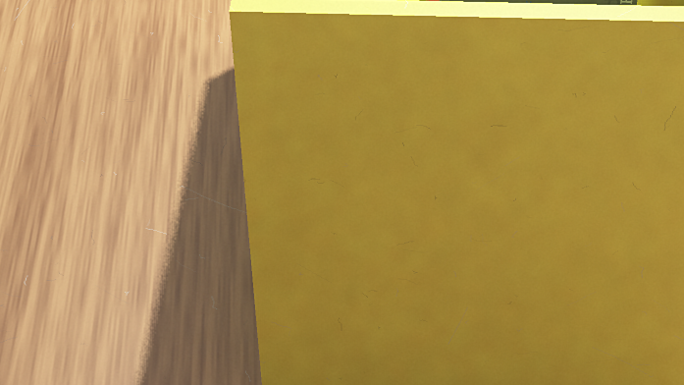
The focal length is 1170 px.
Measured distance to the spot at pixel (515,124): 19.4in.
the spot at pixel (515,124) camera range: 19.4in
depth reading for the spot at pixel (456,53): 18.5in
